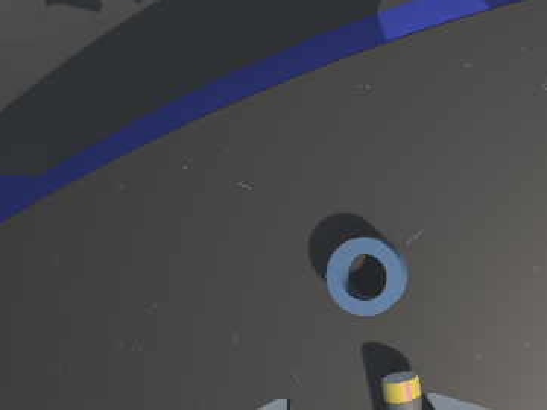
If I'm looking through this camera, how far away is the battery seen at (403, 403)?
Somewhere near 30 cm.
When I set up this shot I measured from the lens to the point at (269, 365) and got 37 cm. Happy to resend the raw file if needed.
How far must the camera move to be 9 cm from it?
That comes to 28 cm.
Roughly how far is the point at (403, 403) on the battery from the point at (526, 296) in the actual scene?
11 cm
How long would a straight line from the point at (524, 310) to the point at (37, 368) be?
49.8 cm
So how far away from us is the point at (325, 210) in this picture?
35.2 cm from the camera.
